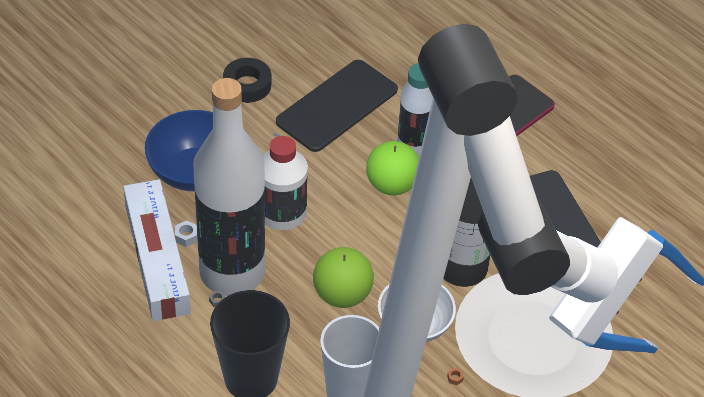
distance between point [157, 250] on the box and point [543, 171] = 0.49 m
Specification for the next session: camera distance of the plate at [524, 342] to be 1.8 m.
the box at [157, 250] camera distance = 1.83 m
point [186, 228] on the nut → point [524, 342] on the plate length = 0.42 m
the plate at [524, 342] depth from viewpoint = 1.81 m
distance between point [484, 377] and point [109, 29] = 0.71 m
